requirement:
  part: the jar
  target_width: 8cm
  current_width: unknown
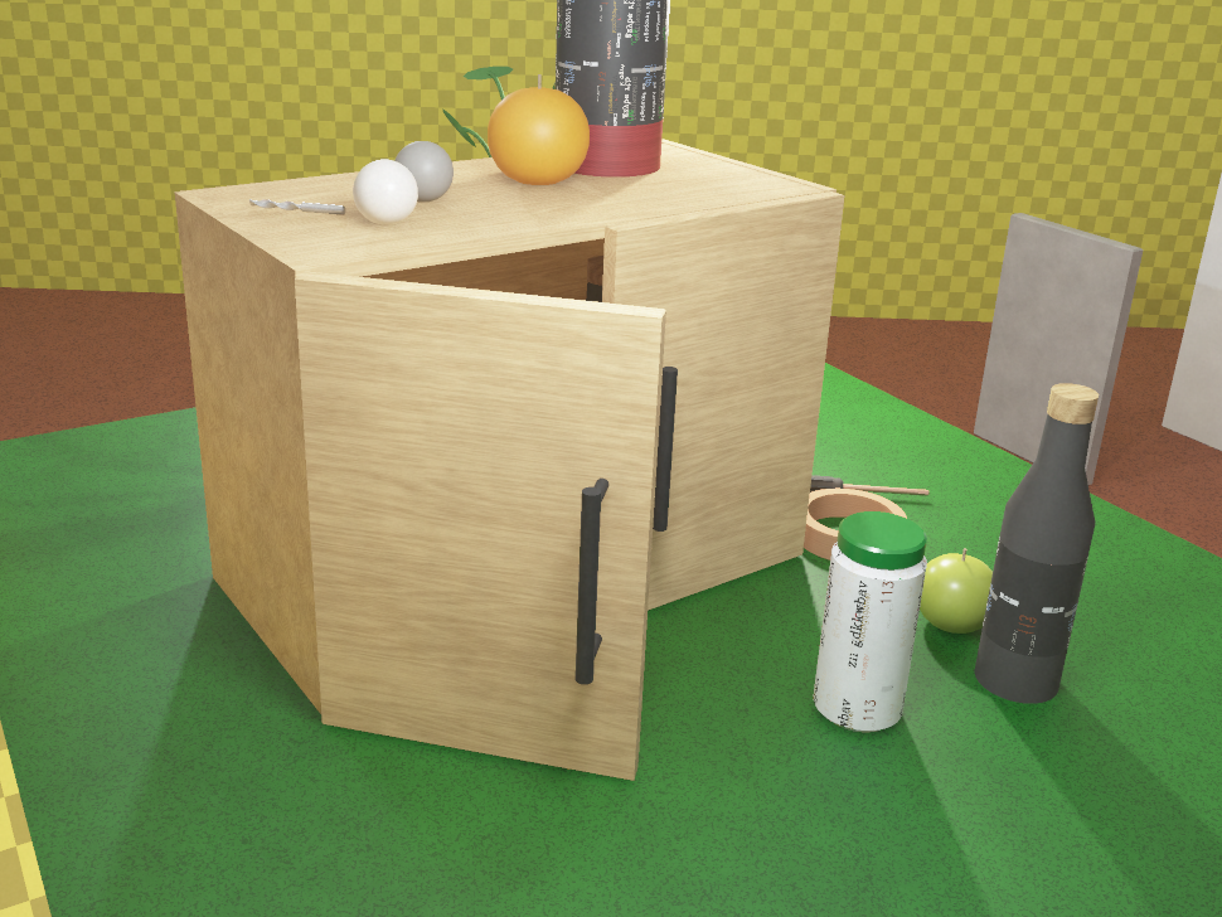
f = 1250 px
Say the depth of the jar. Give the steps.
Real size ~ 6.0 cm
Edge pixels: (824, 614), (914, 629)
Size in pixels = sqrt((914 - 824)**2 + (629 - 614)**2) = 91 px
Distance = focal length * real size / size in pixels = 1250 * 6.0 / 91 = 82.4 cm
